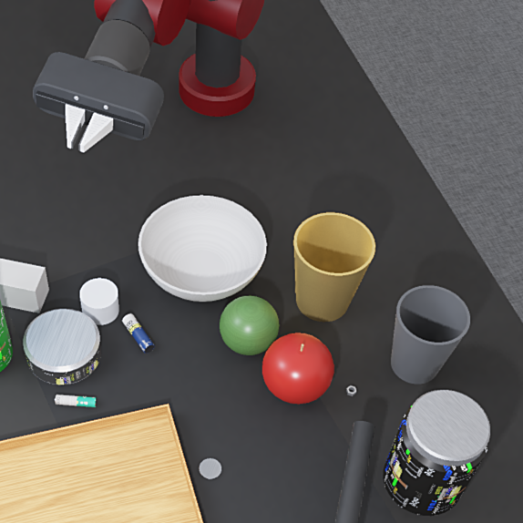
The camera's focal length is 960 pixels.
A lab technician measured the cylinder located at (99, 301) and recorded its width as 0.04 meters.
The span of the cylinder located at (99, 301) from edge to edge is 0.04 meters.
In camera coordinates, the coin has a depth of 0.98 meters.
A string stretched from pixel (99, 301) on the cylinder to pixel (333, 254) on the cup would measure 0.27 meters.
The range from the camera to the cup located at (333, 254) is 1.09 meters.
